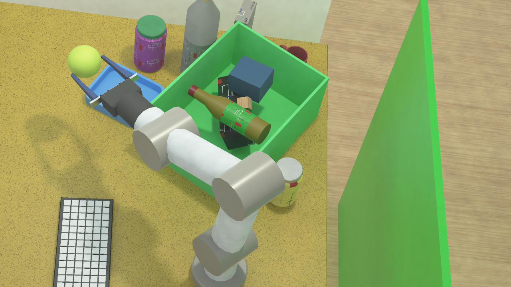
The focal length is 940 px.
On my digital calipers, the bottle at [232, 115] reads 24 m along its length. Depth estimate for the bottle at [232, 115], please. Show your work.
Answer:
24 m can't be right, so I'll go by the picture.
True size ≈ 23.7 cm
Endpoints: (189, 88), (266, 135)
Size in the image = √((266 − 189)² + (135 − 88)²) = 90 px
Depth = focal length × true size ÷ size in the image = 940 × 23.7 ÷ 90 = 247.5 cm
